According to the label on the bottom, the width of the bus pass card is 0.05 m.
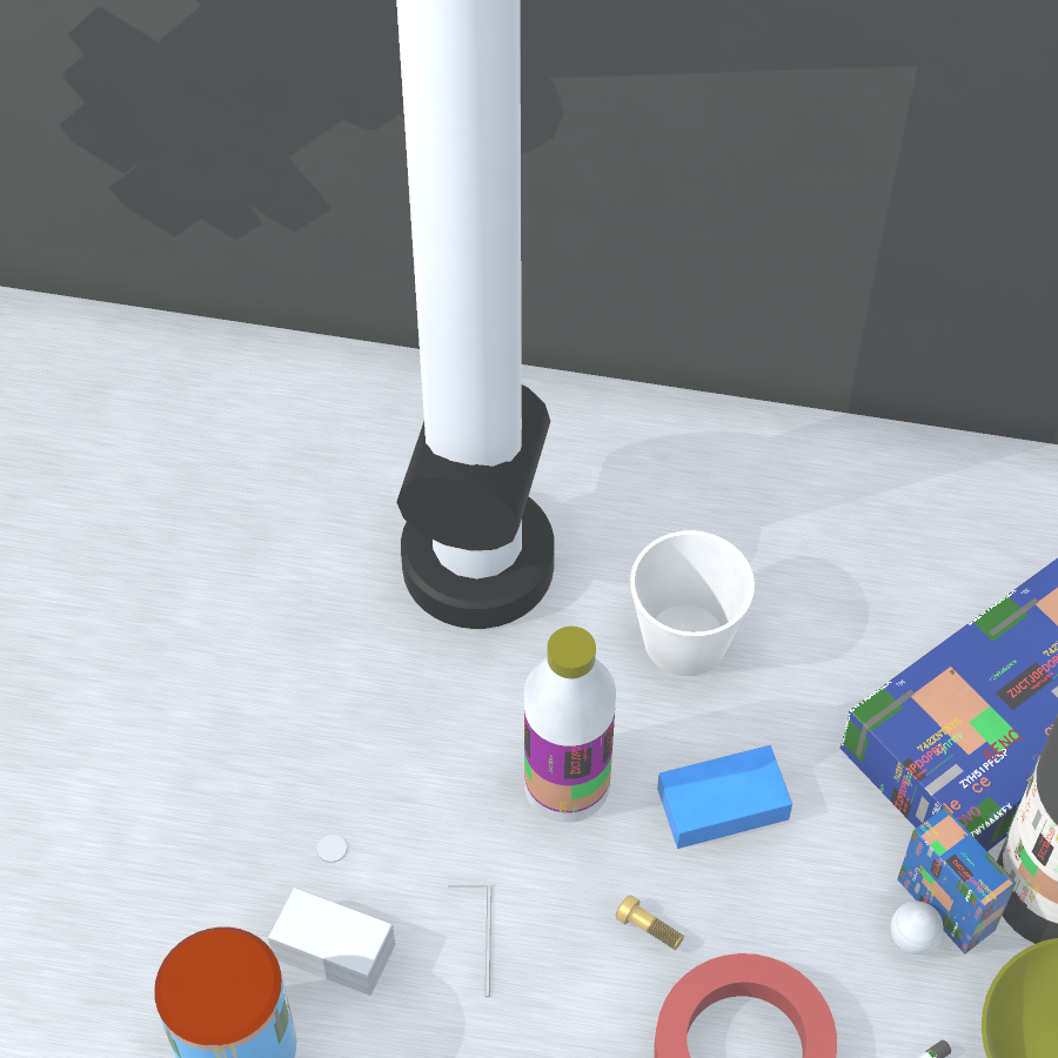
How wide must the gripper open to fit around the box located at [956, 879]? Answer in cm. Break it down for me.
Distance ≈ 142.4 cm
Edges: (912, 832), (997, 926)
Size in pixels = √((997 − 912)² + (926 − 832)²) = 127 px
Focal length ≈ 2190 px
True size = distance × size in pixels / focal length = 142.4 × 127 / 2190 = 8.3 cm
